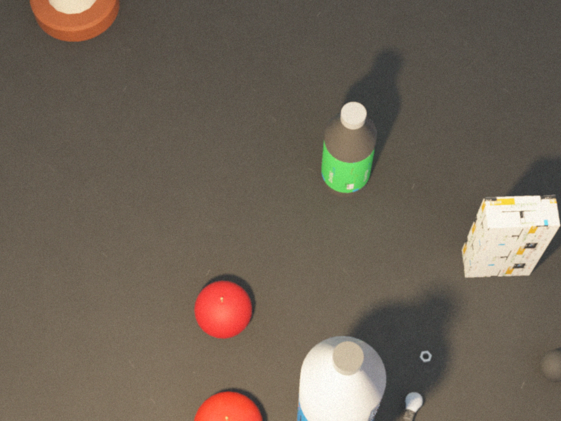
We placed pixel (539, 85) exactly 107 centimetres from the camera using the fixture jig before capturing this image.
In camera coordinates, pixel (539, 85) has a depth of 107 centimetres.
